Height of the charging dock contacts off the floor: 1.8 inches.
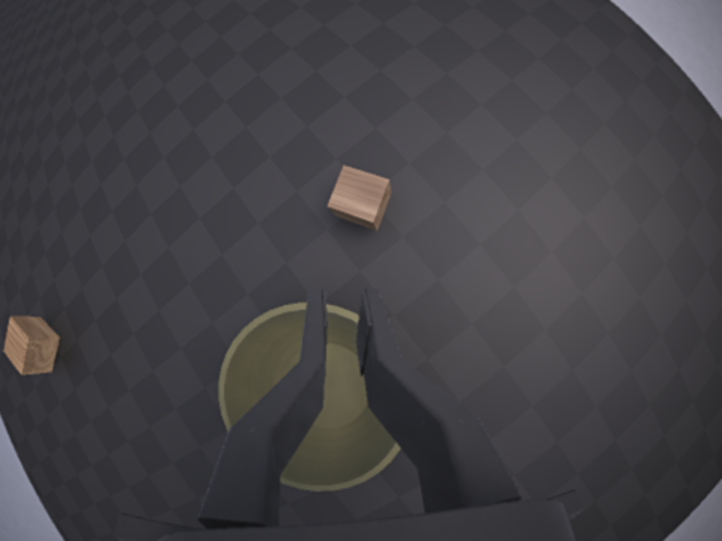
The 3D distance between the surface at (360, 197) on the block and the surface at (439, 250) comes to 2 inches.
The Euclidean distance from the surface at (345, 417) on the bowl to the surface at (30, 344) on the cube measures 9.2 inches.
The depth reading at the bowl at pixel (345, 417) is 7.2 inches.
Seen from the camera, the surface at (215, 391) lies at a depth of 7.7 inches.
